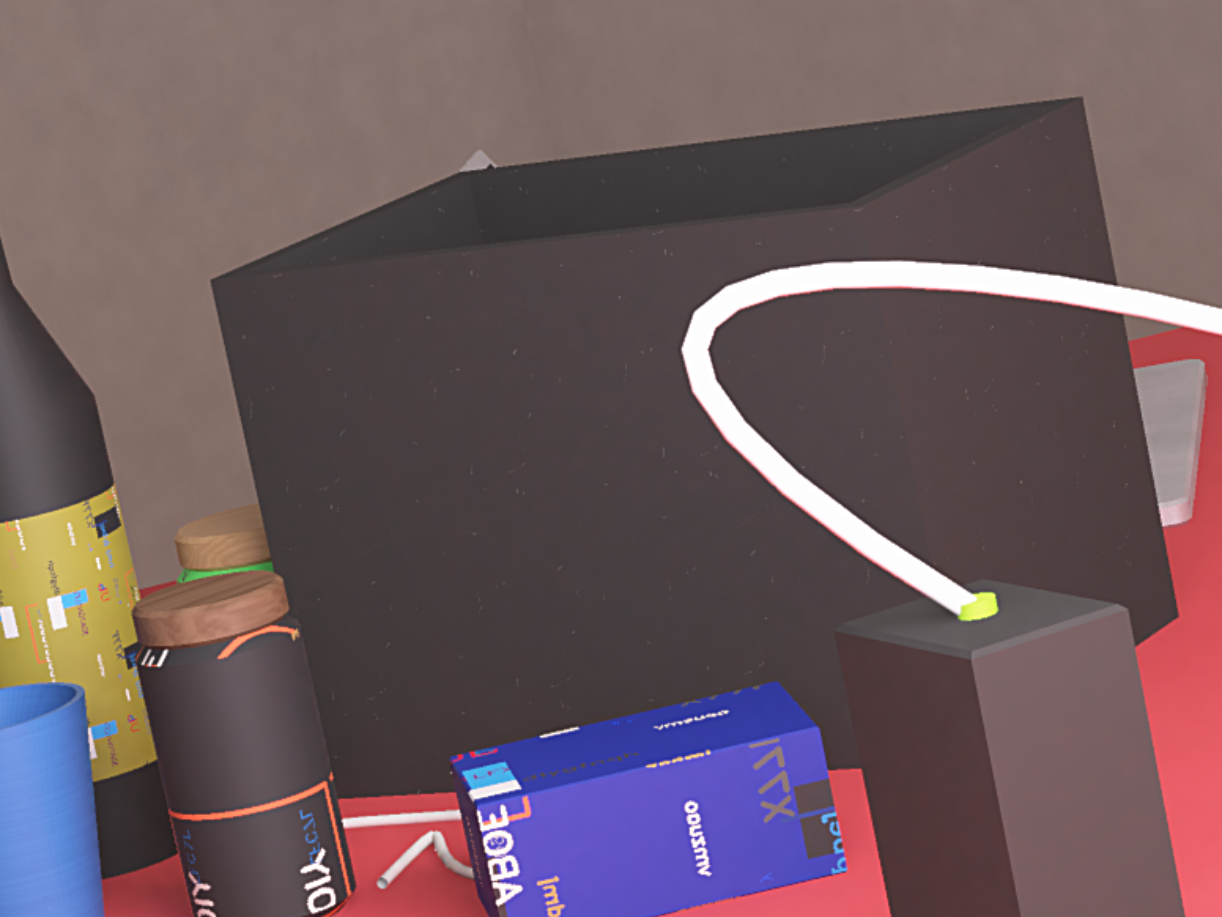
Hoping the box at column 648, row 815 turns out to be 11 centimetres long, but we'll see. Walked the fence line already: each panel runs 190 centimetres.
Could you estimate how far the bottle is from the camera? 236 centimetres.
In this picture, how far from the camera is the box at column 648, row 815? Close to 216 centimetres.
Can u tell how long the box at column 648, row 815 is 13 centimetres.
